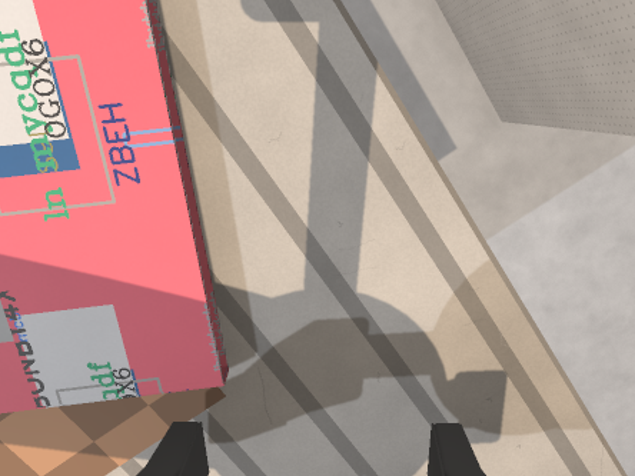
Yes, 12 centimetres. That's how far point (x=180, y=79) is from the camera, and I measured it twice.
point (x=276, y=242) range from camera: 13 centimetres
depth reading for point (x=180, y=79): 12 centimetres
